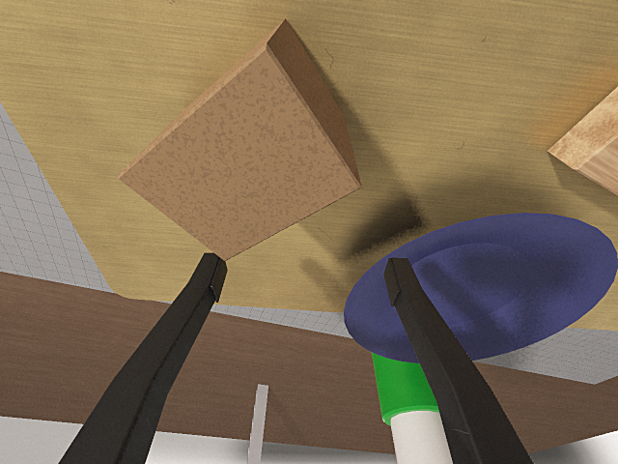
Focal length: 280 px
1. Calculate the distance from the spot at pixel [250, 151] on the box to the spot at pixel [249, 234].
3.2 centimeters.
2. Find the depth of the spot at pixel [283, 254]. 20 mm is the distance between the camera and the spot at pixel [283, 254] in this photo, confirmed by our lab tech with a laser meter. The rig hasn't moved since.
That 20 mm doesn't fit this picture. I'd estimate 19.6 centimeters.
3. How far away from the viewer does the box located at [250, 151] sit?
7.9 centimeters.
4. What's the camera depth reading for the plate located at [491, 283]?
20.9 centimeters.
